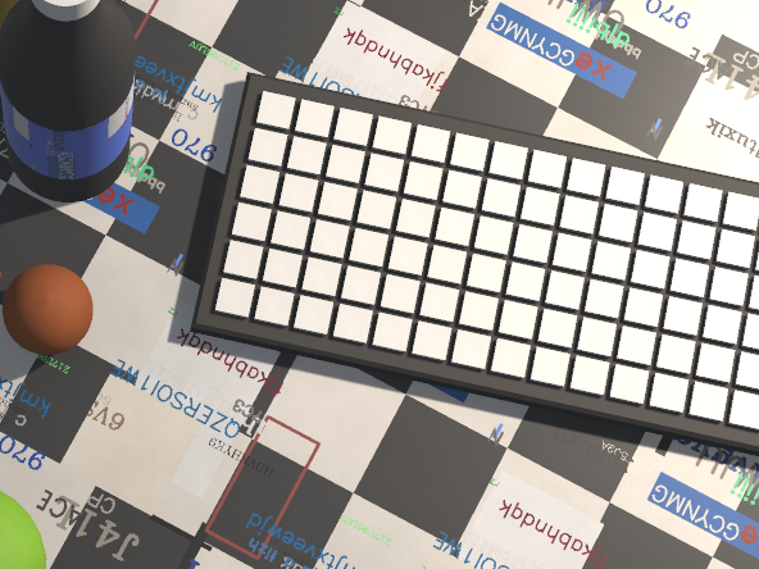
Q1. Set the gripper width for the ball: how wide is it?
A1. 4.2 cm

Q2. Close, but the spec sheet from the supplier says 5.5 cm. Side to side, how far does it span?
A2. 5.5 cm

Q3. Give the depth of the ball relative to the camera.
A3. 149.2 cm

